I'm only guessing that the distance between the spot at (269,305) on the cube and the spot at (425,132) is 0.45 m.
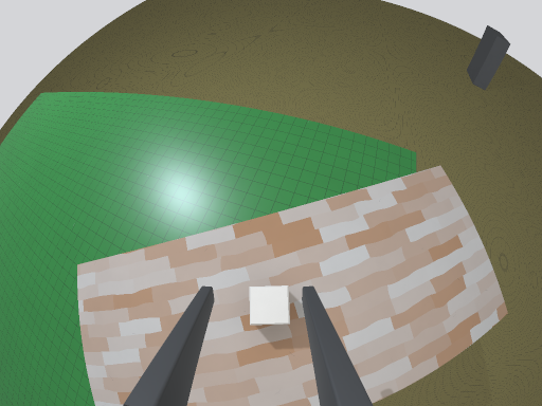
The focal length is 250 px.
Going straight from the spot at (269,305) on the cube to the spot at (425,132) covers 1.598 m.
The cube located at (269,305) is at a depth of 0.229 m.
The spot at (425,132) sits 1.343 m from the camera.
